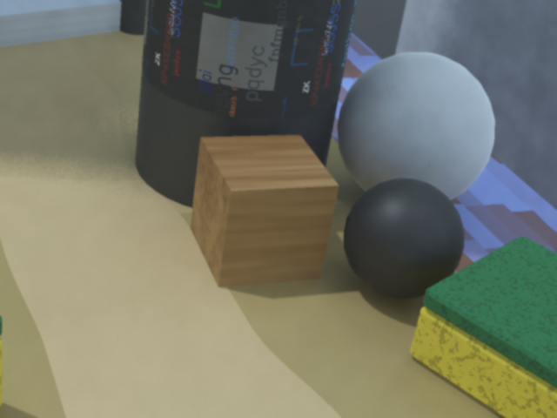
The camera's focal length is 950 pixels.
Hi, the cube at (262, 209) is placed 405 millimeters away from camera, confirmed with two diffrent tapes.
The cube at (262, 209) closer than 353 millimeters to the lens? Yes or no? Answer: no
